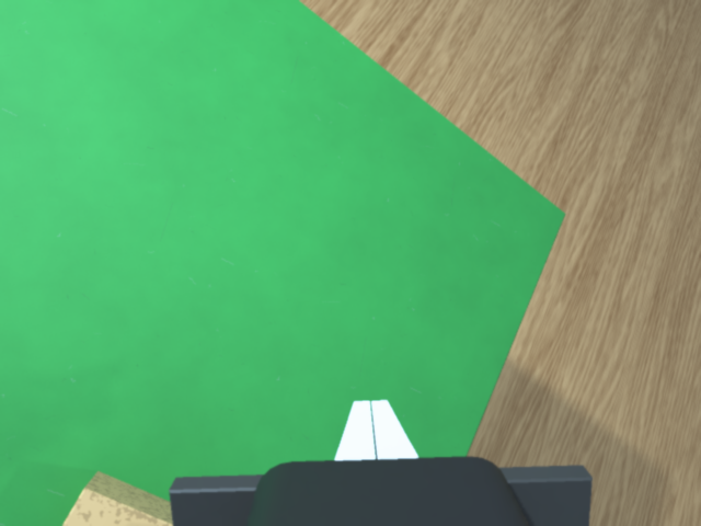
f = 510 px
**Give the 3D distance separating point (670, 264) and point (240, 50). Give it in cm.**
165.4

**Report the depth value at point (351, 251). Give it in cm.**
39.9

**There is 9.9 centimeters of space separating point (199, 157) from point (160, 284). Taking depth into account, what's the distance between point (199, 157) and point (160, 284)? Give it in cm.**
9.9

